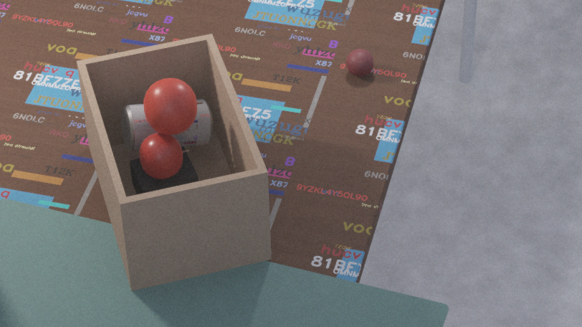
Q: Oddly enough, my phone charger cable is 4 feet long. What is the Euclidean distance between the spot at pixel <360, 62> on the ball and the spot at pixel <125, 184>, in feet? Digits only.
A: 1.4
